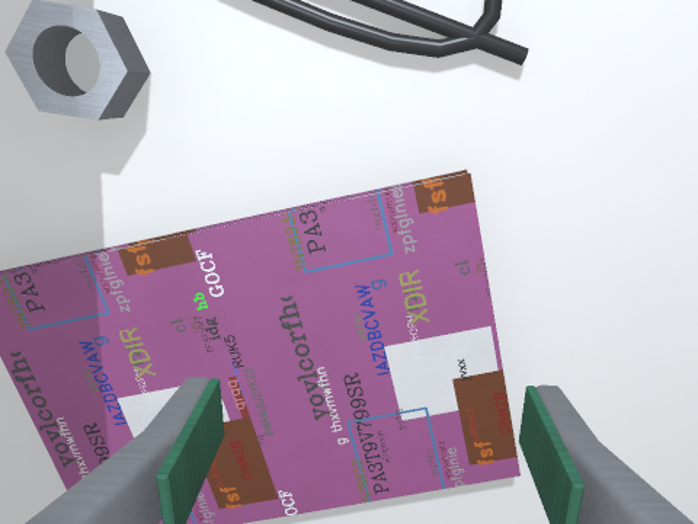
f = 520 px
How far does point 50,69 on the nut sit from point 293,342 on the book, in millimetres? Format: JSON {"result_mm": 145}
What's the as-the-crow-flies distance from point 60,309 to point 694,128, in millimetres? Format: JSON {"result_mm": 283}
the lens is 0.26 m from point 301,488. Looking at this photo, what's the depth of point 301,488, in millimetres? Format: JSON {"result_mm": 260}
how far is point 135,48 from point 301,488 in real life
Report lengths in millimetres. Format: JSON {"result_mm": 210}
